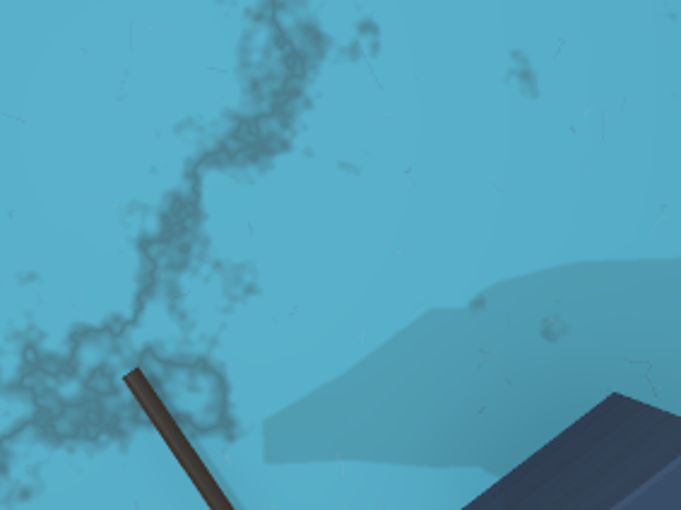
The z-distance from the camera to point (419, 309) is 22.2 centimeters.
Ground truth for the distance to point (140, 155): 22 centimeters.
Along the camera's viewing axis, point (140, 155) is 22 centimeters out.
